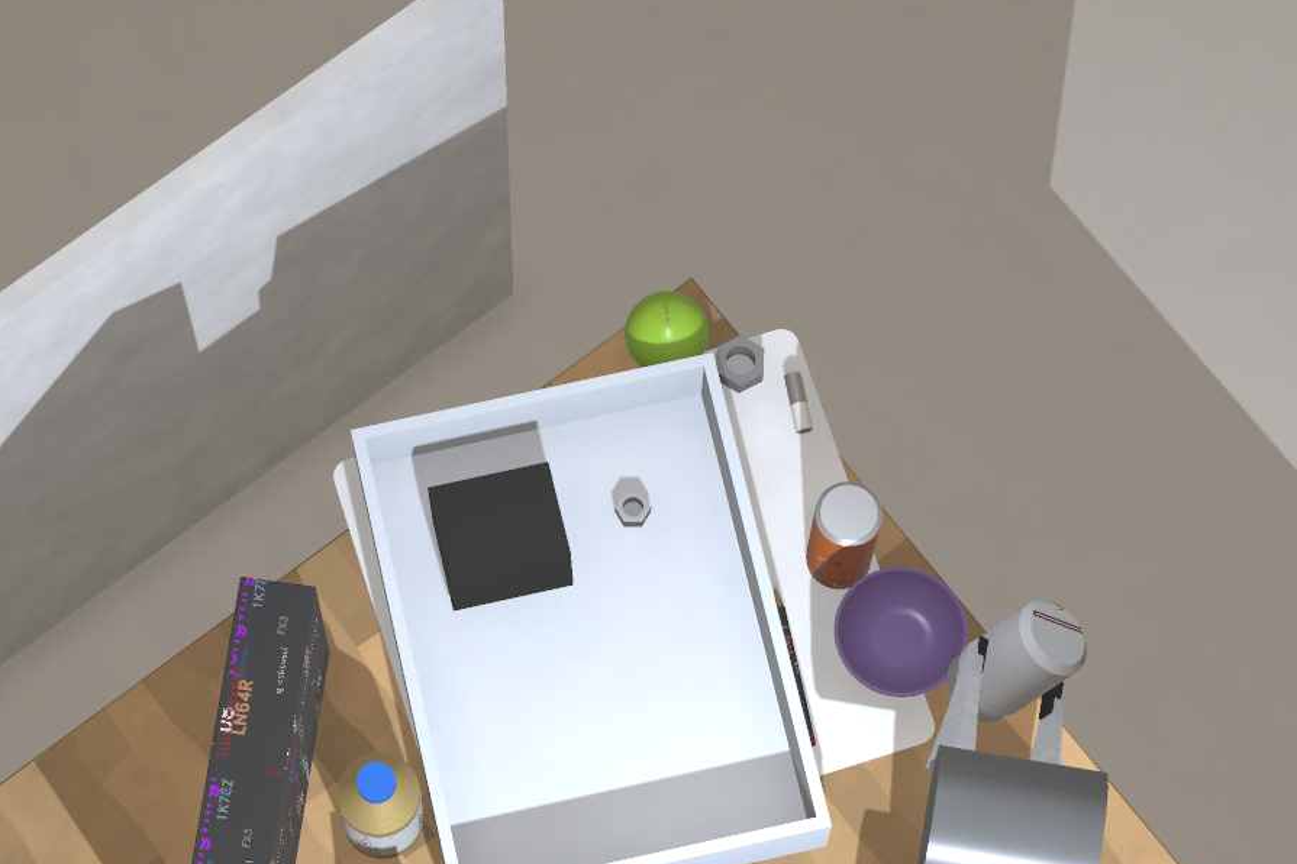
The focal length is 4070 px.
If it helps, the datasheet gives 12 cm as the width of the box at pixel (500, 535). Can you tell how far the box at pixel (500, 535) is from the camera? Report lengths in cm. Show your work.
Actual size = 12.0 cm (from the question)
Opposite edges: (440, 549), (563, 522)
Apparent size = √((563 − 440)² + (549 − 522)²) = 126 px
Distance from the camera = focal length × actual size ÷ apparent size = 4070 × 12.0 ÷ 126 = 387.6 cm
